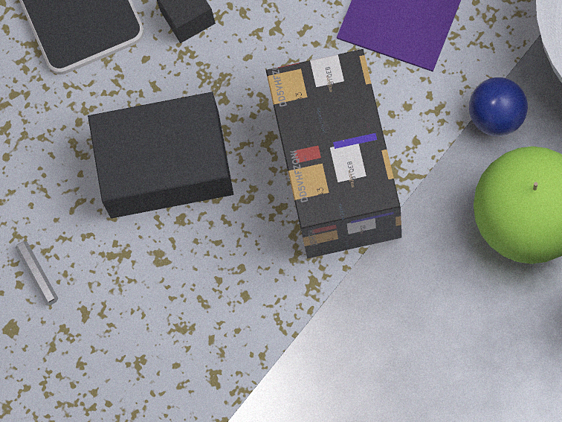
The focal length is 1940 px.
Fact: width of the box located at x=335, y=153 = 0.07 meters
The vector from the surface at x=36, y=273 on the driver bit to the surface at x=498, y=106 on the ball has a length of 0.35 meters.
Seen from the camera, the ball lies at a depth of 1.39 meters.
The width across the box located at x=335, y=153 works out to 0.07 meters.
